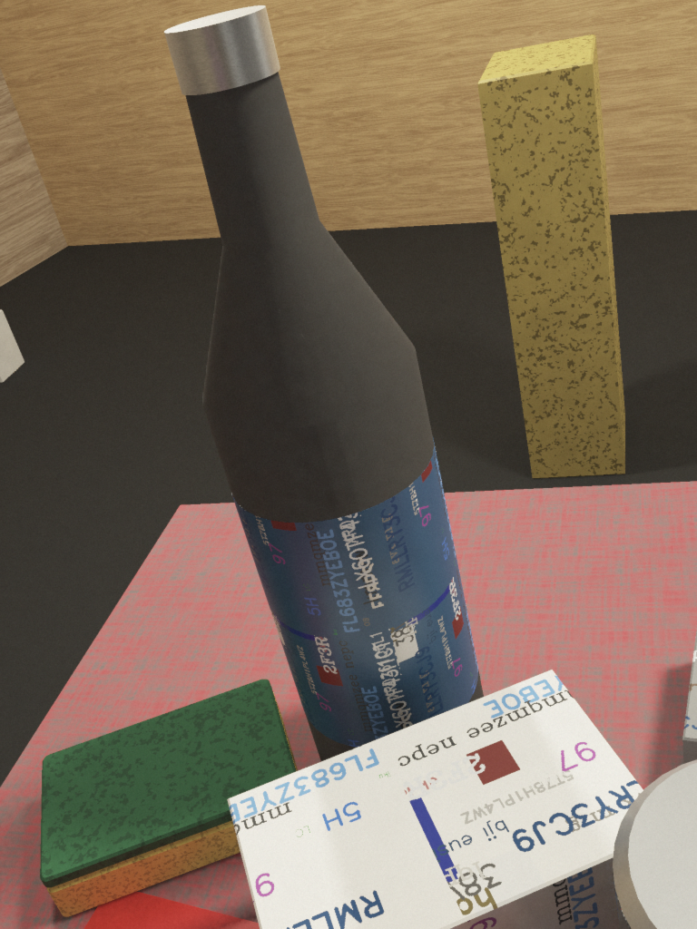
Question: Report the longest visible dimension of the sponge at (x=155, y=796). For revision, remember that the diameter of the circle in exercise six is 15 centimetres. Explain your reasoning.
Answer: Depth ~ 39.8 cm
Opposite edges: (41, 841), (291, 753)
Size in the image = sqrt((291 - 41)**2 + (841 - 753)**2) = 265 px
Focal length ~ 960 px
Actual size = depth * size in the image / focal length = 39.8 * 265 / 960 = 11.0 cm
